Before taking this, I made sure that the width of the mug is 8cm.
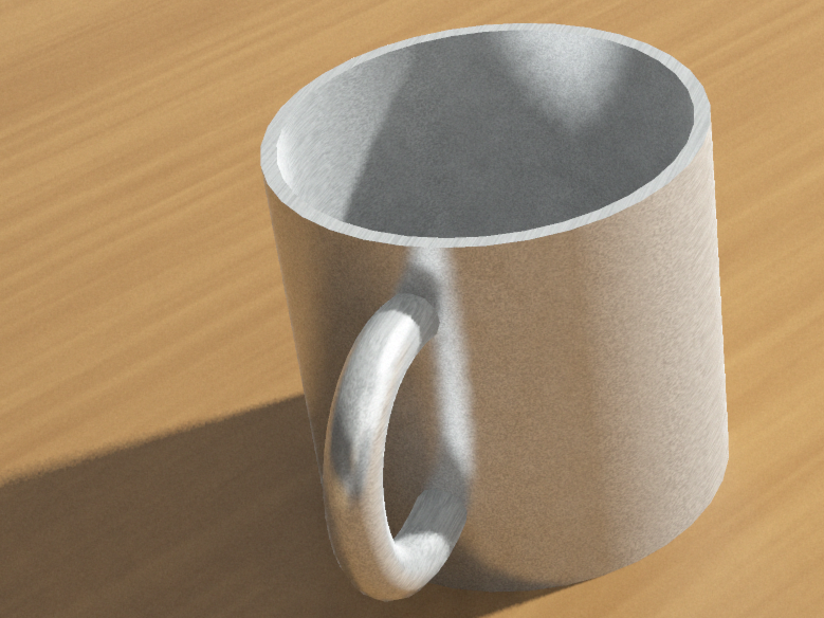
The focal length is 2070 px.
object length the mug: 11.3cm
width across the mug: 8cm
